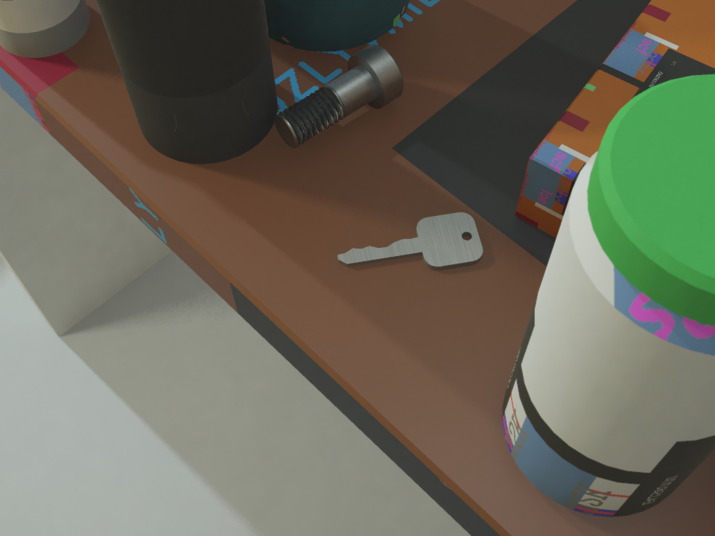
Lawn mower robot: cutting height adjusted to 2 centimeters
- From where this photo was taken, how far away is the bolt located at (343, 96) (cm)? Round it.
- ~35 centimeters.
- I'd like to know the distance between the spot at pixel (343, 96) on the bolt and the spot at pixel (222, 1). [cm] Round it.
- ~7 centimeters.
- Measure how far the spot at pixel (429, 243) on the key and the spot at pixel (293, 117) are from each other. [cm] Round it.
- ~8 centimeters.
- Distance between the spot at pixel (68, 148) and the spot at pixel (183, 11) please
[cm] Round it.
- ~13 centimeters.
